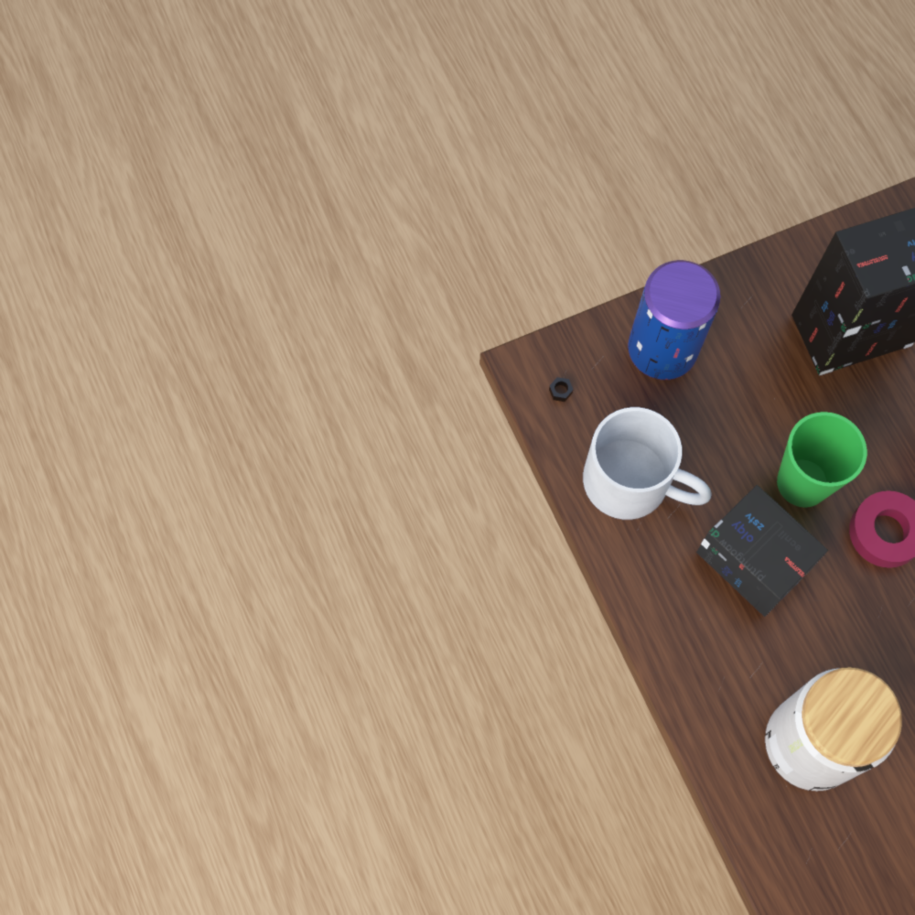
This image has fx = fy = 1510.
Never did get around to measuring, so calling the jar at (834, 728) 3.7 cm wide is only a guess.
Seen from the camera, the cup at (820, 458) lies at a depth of 136.8 cm.
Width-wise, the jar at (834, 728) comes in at 8 cm.
